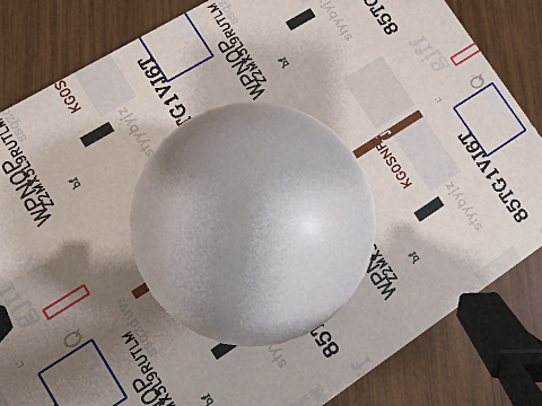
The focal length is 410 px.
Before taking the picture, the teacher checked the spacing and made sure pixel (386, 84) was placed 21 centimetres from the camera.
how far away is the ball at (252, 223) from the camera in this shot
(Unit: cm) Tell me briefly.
Depth: 11 centimetres.

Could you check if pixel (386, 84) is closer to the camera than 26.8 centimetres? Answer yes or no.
Yes

